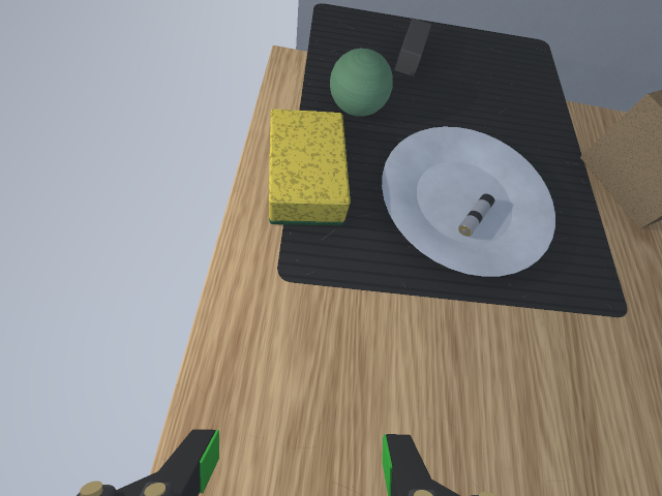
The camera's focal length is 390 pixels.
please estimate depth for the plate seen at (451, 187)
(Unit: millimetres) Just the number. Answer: 407
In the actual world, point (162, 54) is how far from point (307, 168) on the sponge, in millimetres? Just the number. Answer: 1740
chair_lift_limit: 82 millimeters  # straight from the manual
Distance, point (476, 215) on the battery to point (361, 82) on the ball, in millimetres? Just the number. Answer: 172
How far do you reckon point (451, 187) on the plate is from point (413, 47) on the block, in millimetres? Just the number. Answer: 185
